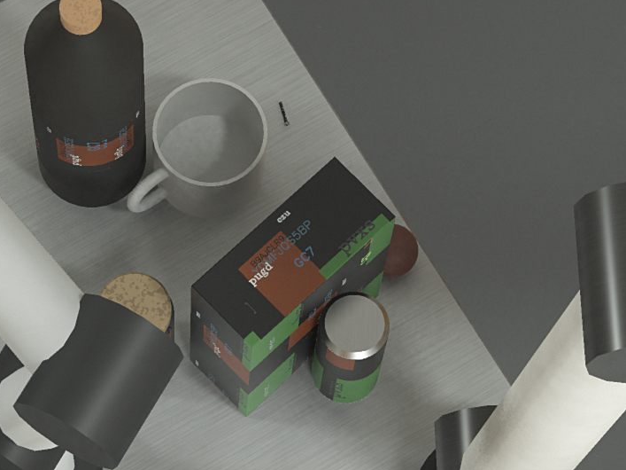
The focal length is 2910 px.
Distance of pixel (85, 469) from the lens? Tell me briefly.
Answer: 2.2 metres.
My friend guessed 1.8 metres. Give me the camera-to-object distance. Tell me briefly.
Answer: Maybe 2.2 metres.
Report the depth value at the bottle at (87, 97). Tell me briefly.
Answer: Around 2.1 metres.
